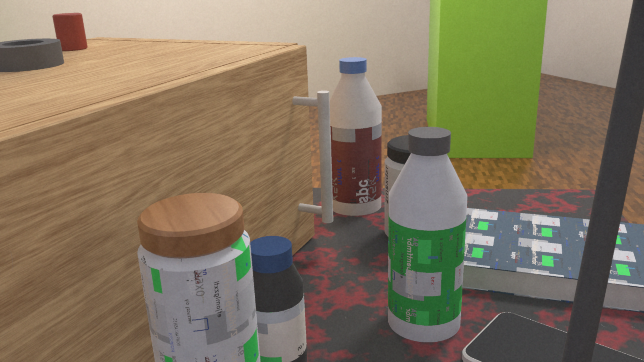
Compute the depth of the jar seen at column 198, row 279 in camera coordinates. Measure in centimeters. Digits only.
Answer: 29.8
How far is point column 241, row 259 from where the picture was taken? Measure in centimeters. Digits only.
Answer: 31.2
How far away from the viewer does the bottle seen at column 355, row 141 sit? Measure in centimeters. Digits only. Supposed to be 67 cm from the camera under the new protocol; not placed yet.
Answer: 64.8
